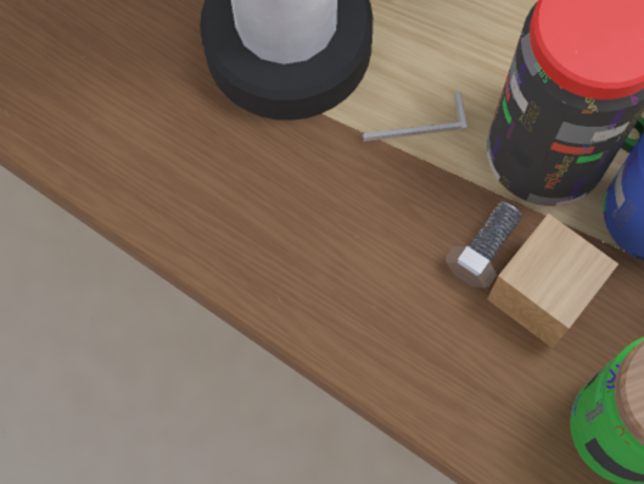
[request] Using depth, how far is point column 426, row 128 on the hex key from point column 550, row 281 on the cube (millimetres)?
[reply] About 128 mm.
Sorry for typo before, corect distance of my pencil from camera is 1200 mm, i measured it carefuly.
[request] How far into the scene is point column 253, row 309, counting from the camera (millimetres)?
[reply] About 616 mm.
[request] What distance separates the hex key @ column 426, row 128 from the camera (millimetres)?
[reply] About 646 mm.
